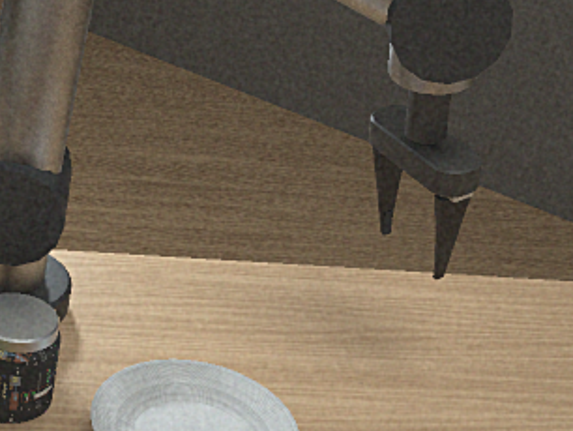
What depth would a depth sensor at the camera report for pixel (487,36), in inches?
45.3 in
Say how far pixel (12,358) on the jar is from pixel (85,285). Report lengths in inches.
10.9 in
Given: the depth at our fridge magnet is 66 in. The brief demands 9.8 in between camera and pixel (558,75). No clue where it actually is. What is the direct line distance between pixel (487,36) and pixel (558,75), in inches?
107 in
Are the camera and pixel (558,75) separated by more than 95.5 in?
Yes
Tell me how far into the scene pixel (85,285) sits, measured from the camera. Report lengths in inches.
55.2 in
